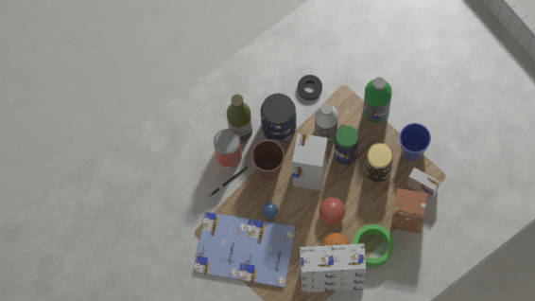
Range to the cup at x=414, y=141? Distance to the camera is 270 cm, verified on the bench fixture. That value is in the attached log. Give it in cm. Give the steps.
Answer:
Depth ≈ 270.0 cm, as given
No estimate is needed, so the answer is 270.0 cm.
